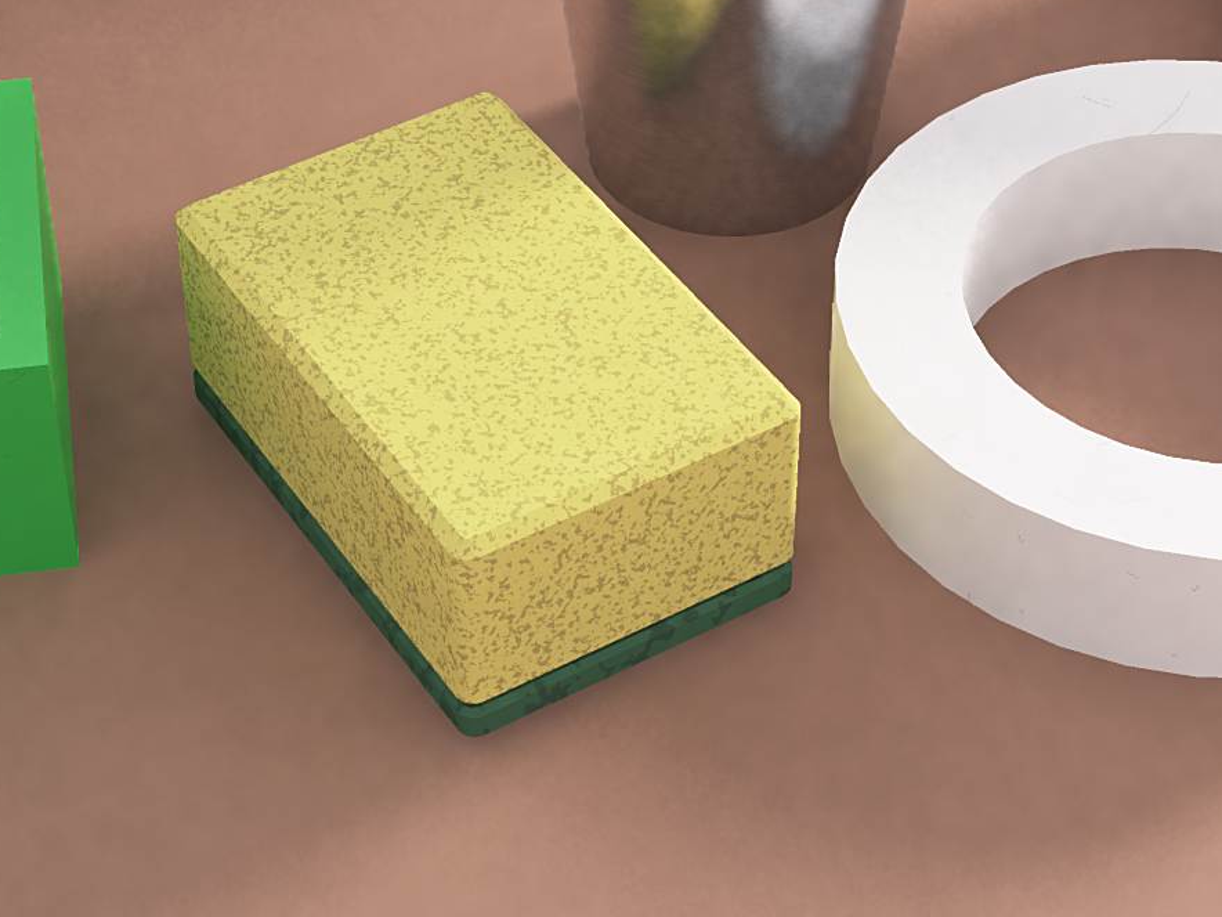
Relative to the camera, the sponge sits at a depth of 462 millimetres.
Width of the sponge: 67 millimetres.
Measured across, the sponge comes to 67 millimetres.
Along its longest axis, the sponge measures 94 millimetres.
